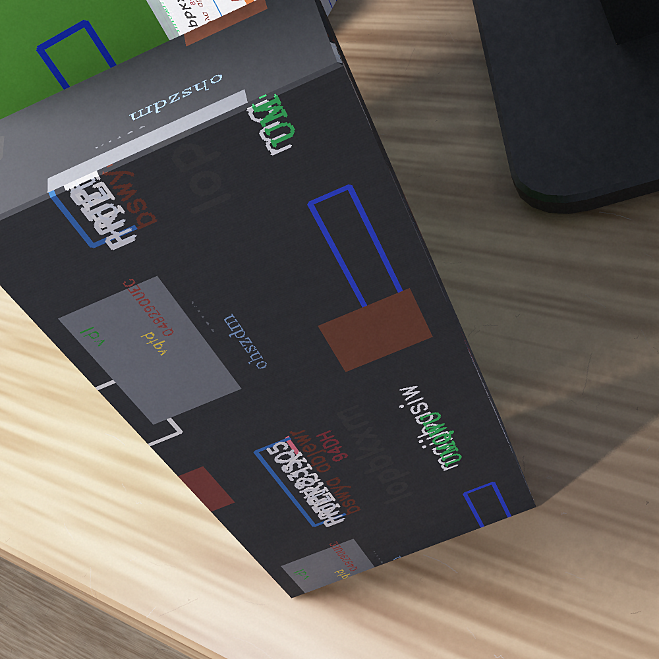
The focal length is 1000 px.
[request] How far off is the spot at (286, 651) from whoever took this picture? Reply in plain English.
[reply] The spot at (286, 651) has a depth from the camera of 31.6 centimeters.
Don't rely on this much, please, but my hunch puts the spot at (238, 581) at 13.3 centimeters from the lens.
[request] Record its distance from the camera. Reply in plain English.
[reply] Relative to the camera, the spot at (238, 581) sits at a depth of 33.8 centimeters.
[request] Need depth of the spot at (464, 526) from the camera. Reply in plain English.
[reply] The spot at (464, 526) is at a depth of 31.4 centimeters.
